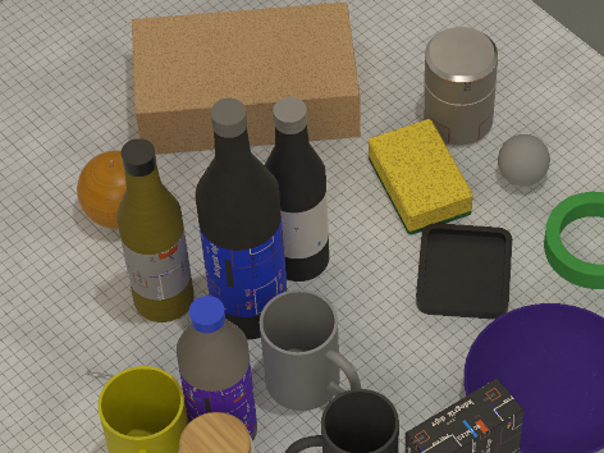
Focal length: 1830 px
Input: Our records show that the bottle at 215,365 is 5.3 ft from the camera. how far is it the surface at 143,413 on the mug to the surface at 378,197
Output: 1.2 ft
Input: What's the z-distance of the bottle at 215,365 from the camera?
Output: 5.3 ft
